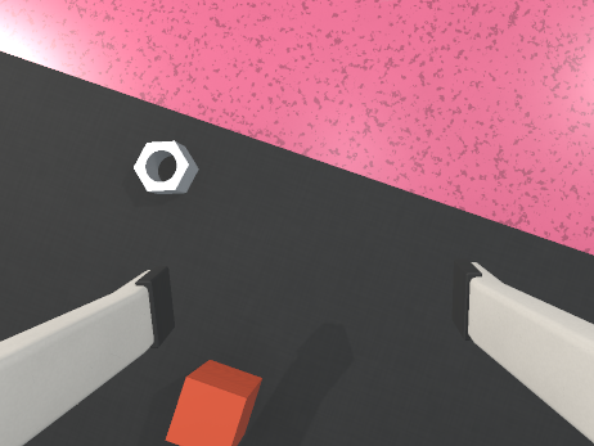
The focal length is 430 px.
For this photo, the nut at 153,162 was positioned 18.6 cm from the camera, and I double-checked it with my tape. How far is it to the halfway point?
9.3 cm
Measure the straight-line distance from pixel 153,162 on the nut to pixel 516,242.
15.3 cm
